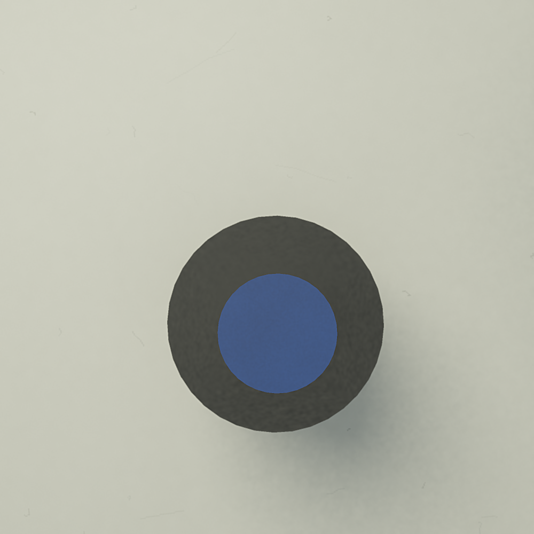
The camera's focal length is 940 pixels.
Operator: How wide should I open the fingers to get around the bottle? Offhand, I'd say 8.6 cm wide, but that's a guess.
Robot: 6.6 cm
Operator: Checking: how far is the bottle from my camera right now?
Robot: 23.5 cm
